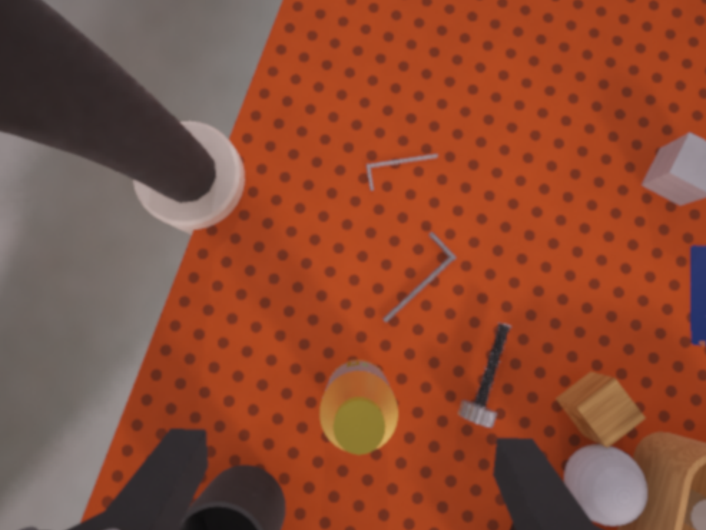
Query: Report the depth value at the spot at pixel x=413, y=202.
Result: The range from the camera to the spot at pixel x=413, y=202 is 41.9 centimetres.
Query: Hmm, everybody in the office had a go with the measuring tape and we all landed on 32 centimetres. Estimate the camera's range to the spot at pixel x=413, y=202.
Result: The z-distance from the camera to the spot at pixel x=413, y=202 is 32 centimetres.
